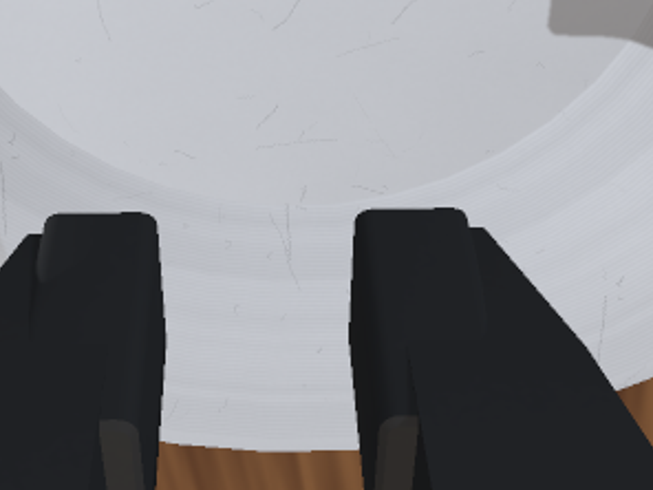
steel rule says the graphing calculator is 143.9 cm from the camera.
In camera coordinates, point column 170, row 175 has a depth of 16.2 cm.
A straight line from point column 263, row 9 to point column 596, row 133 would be 4.8 cm long.
